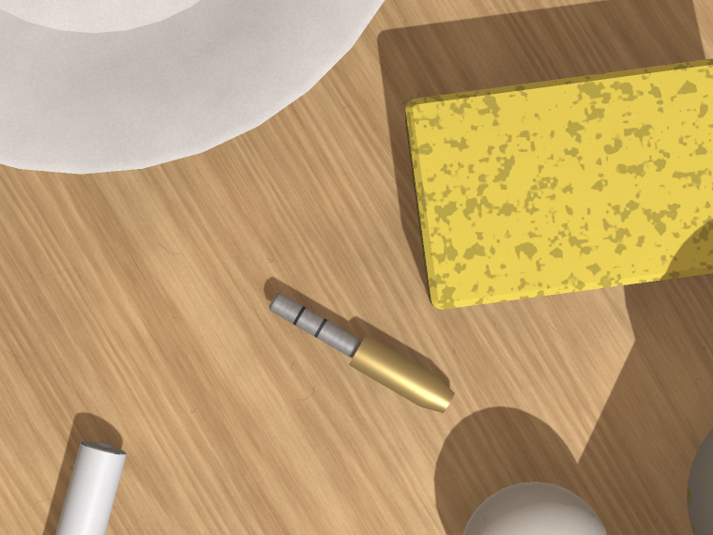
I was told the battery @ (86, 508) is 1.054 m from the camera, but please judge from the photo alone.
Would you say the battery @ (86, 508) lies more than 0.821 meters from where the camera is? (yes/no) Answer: no
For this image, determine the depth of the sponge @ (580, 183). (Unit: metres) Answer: 0.477 meters
